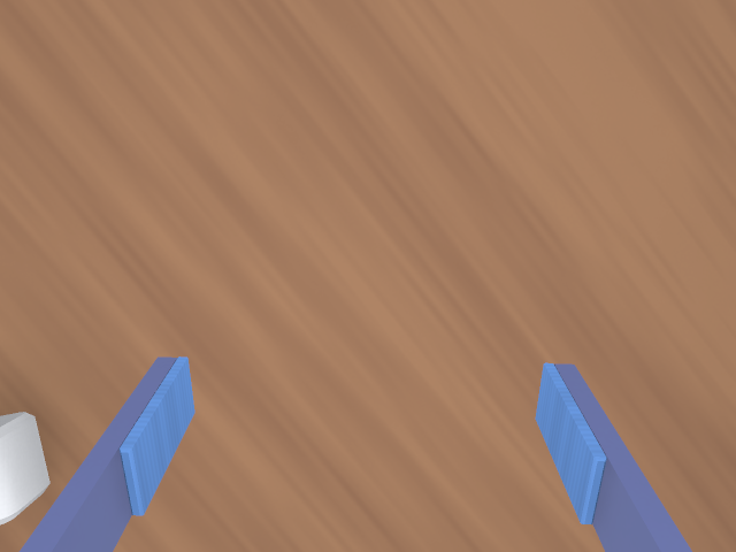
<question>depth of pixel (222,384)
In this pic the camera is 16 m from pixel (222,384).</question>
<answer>I think there's been a mix-up: it looks like 16.4 cm, not 16 m.</answer>
